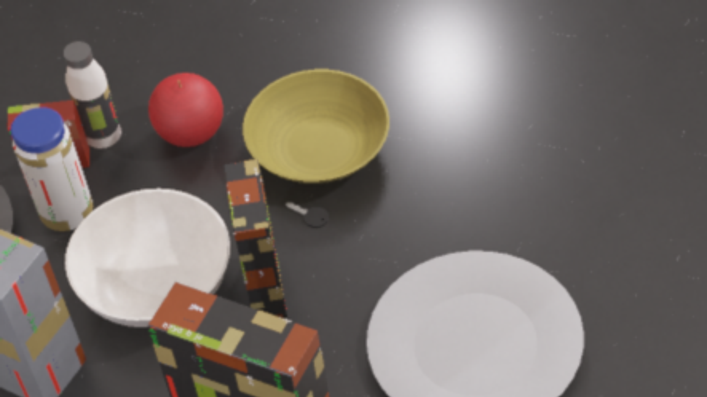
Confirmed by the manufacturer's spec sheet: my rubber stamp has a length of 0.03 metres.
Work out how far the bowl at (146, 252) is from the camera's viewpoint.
About 1.97 metres.
